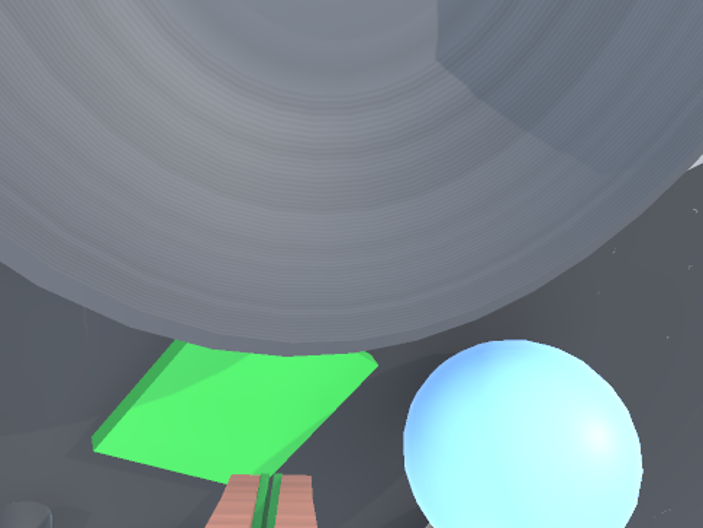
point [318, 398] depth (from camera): 16cm
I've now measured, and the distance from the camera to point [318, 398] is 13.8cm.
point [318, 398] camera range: 13.8cm
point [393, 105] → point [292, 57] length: 2.1cm
